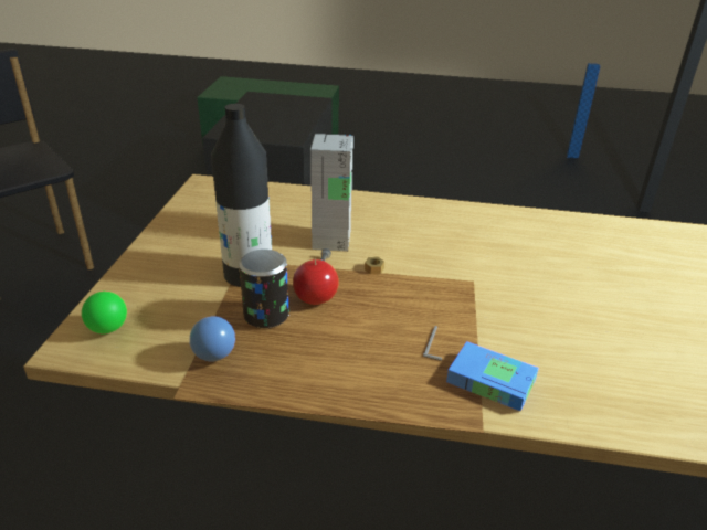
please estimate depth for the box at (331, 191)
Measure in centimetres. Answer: 114.2
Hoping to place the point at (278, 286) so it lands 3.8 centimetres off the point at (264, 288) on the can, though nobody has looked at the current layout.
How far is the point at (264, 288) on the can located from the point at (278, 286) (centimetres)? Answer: 2.4
